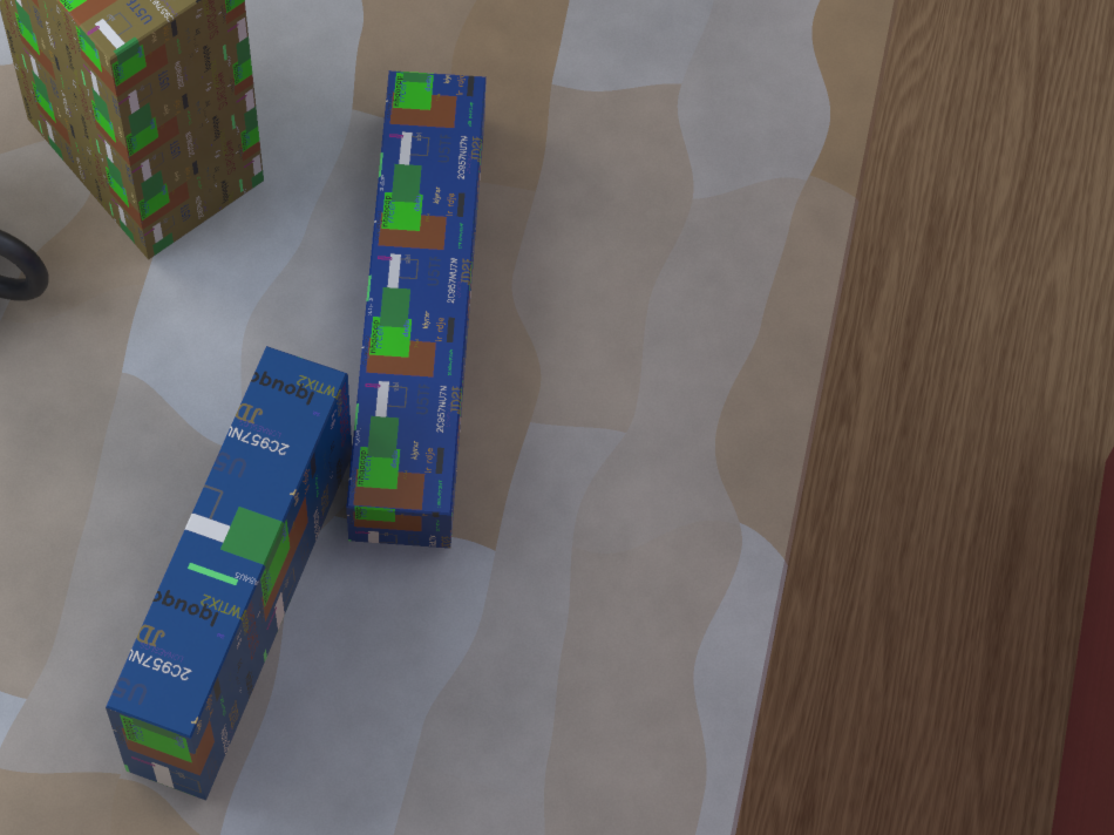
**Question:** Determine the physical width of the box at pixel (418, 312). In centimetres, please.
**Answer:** About 4.5 centimeters across.

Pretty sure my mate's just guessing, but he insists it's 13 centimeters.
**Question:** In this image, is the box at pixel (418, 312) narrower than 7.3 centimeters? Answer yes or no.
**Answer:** Yes.

